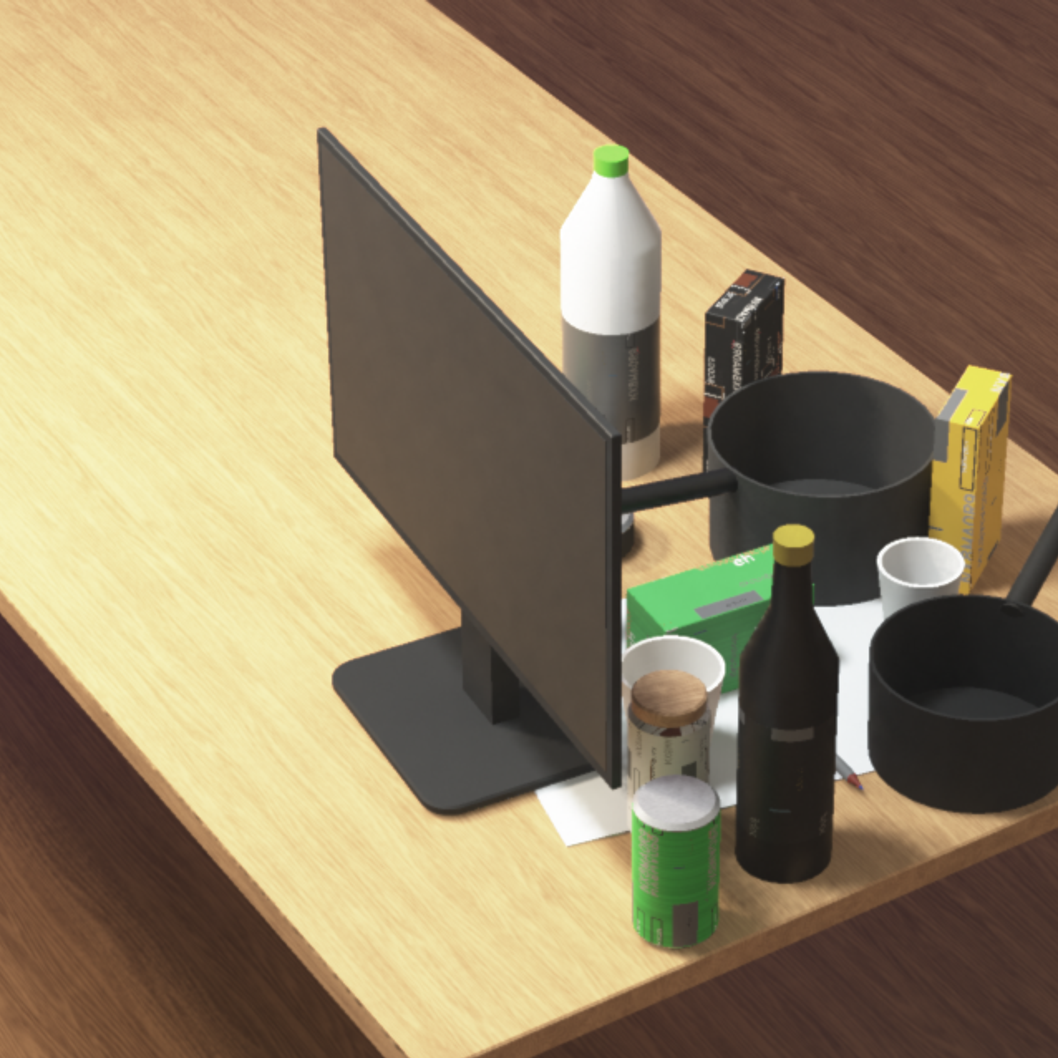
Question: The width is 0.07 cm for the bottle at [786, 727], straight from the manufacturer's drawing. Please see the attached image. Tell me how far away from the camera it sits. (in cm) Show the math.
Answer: 0.07 cm can't be right, so I'll go by the picture.
Physical size ≈ 7.5 cm
Opposite edges: (738, 702), (837, 705)
Size in pixels = √((837 - 738)² + (705 - 702)²) = 99 px
Focal length ≈ 3680 px
Depth = focal length × physical size / size in pixels = 3680 × 7.5 / 99 = 278.8 cm
